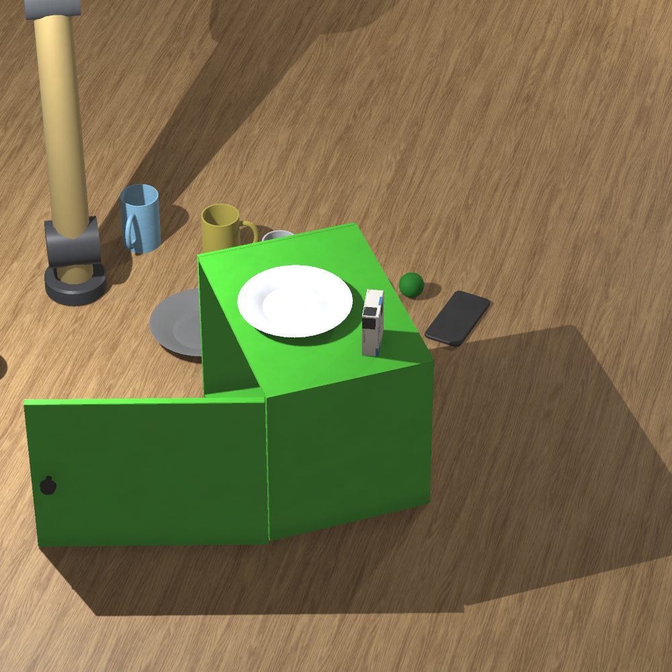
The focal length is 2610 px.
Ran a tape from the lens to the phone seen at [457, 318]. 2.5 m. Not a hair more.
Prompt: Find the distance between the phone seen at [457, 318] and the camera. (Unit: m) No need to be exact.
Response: 2.5 m.

